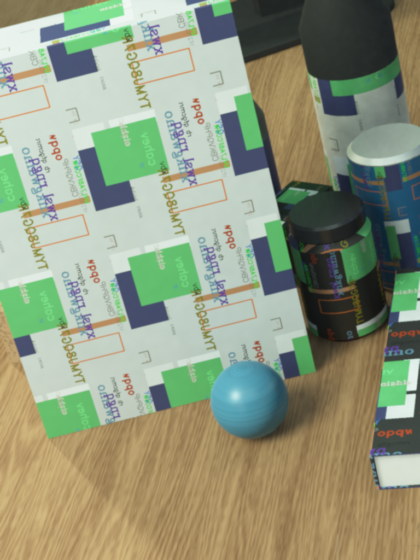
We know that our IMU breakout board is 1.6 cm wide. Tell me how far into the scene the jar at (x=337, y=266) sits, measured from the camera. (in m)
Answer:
1.164
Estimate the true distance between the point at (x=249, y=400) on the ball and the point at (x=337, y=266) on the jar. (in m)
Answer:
0.137
